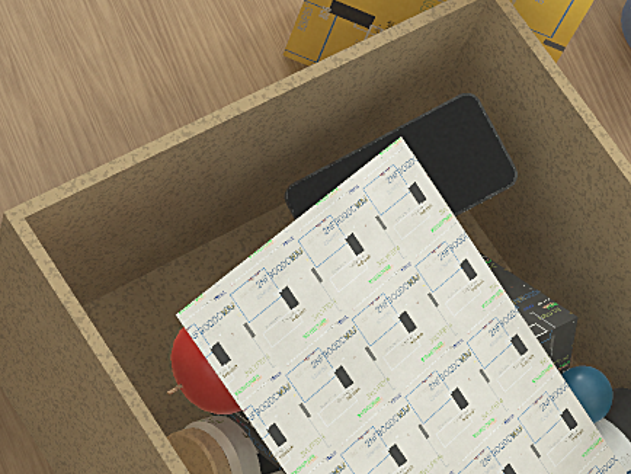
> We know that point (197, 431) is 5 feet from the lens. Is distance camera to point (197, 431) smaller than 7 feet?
Yes.
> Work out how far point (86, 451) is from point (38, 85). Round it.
1 foot.
